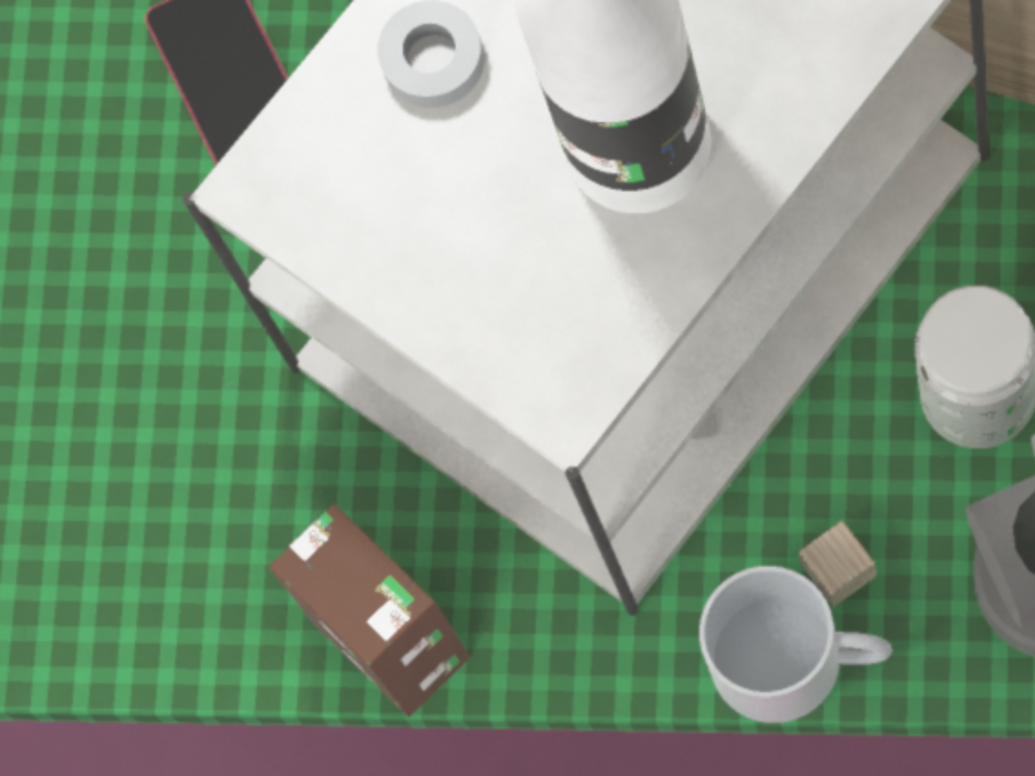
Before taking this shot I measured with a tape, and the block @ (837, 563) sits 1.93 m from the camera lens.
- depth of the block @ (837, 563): 1.93 m
